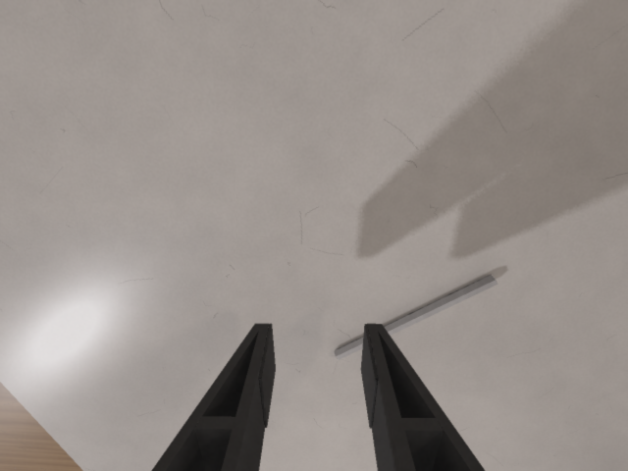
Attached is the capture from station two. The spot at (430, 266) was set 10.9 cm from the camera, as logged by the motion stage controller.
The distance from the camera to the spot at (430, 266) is 10.9 cm.
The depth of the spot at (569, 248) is 10.5 cm.
